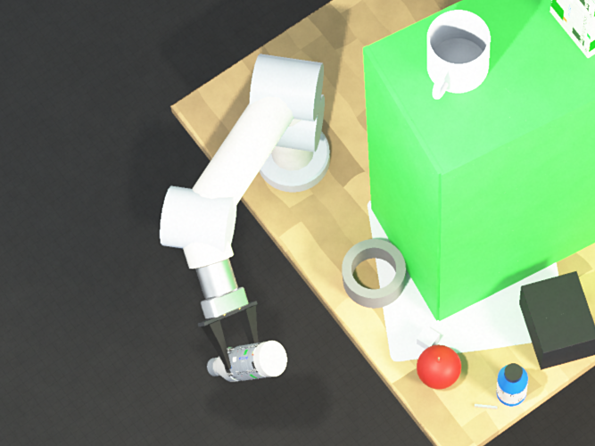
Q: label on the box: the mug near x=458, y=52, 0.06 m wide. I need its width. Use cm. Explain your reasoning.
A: Physical size ≈ 6.0 cm (from the question)
No estimate is needed, so the answer is 6.0 cm.
